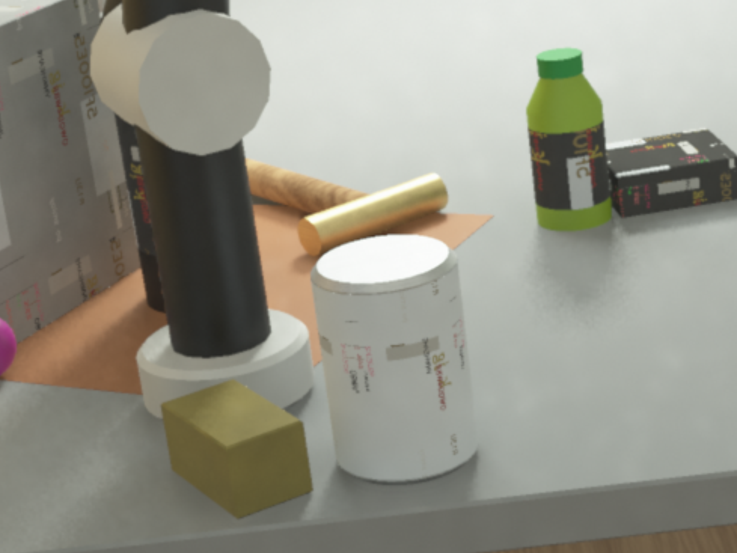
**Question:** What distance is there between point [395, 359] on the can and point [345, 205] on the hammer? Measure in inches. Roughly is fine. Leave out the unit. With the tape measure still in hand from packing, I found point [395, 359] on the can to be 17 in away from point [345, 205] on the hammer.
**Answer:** 17

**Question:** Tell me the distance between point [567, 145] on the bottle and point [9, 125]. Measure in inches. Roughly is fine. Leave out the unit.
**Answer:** 16

